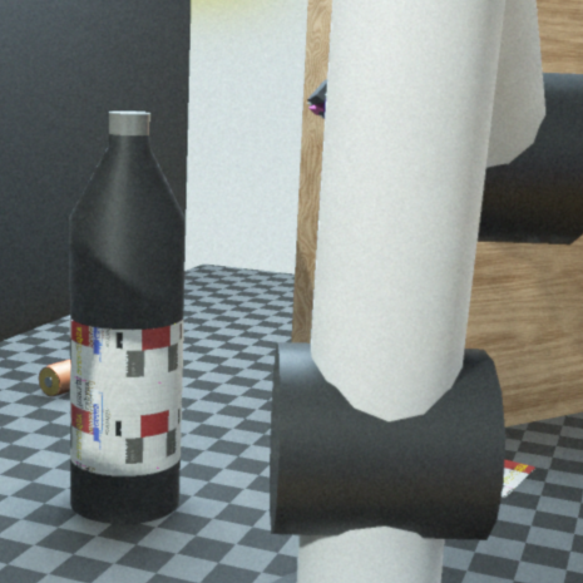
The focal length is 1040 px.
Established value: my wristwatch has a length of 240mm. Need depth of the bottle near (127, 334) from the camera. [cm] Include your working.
Actual span ≈ 8.5 cm
Endpoints: (70, 317), (183, 317)
Span in the image = 183 - 70 = 113 px
Depth = focal length × actual span / span in the image = 1040 × 8.5 / 113 = 78.2 cm
